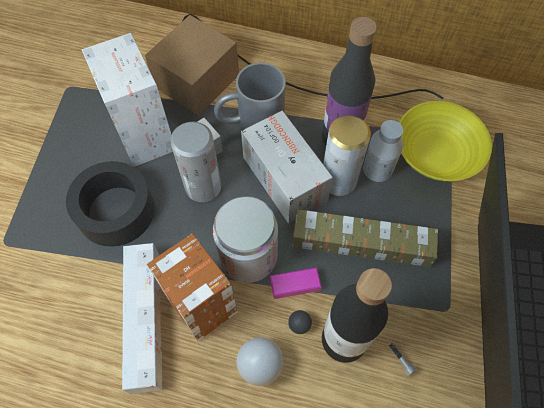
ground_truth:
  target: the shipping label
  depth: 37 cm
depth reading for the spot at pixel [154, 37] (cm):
92
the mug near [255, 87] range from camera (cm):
82
